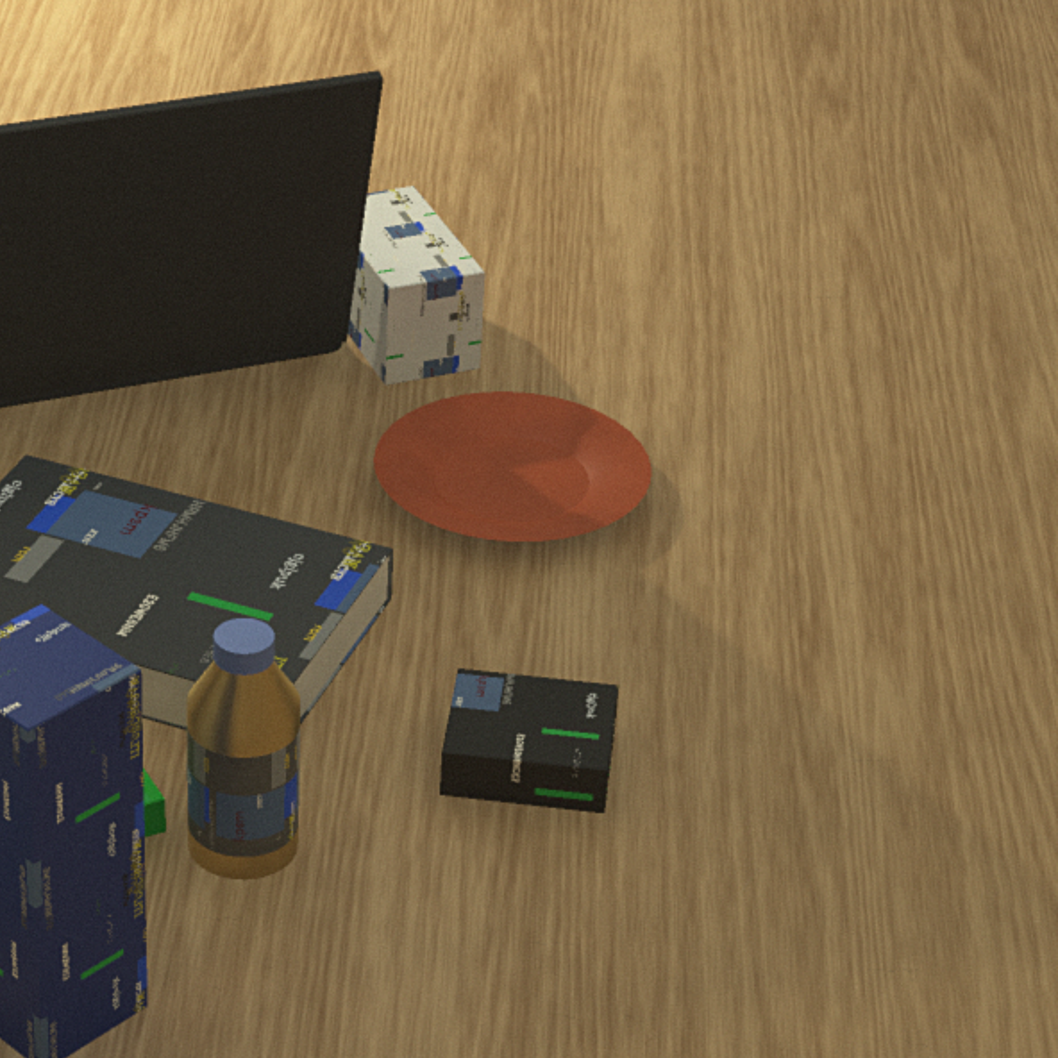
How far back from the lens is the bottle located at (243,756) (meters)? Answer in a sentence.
The camera is 1.53 metres from the bottle located at (243,756).
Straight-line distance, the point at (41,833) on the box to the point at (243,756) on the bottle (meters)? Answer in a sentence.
That's roughly 0.18 metres.
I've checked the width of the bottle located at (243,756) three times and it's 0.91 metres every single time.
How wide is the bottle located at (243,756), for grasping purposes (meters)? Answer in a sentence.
About 0.06 metres, going by the photo. Is 0.91 metres a typo?
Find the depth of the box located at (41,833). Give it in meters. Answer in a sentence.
That's 1.38 metres.
